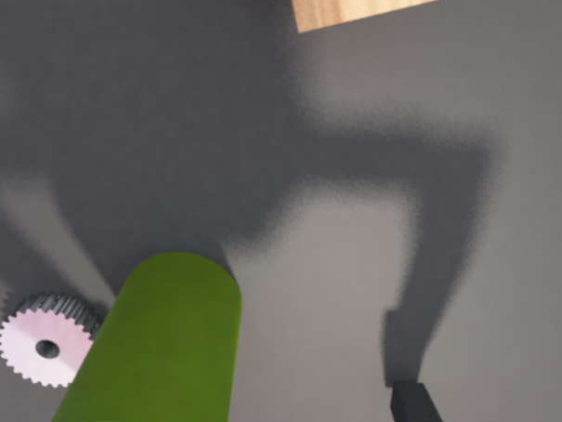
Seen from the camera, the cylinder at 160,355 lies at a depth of 10 centimetres.
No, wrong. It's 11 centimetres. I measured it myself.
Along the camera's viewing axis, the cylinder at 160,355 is 11 centimetres out.
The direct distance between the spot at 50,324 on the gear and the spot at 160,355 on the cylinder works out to 6.3 centimetres.
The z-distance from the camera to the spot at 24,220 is 14.9 centimetres.
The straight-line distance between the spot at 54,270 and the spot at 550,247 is 15.7 centimetres.
